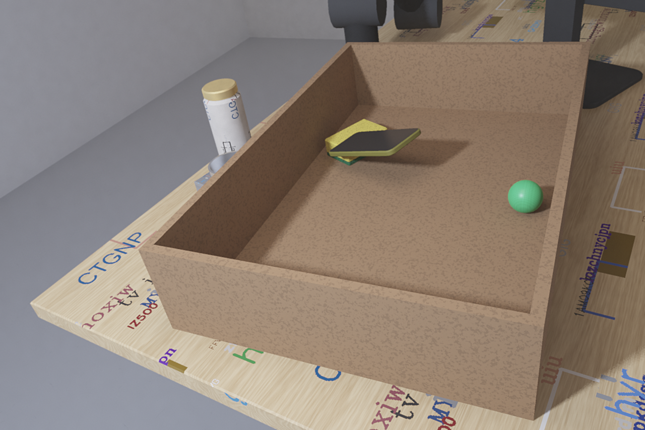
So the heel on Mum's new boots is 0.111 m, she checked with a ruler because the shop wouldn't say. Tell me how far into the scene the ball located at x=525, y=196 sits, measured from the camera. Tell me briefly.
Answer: The depth is 0.706 m.
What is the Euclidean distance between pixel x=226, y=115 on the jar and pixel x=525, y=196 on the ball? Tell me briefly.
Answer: approx 0.463 m
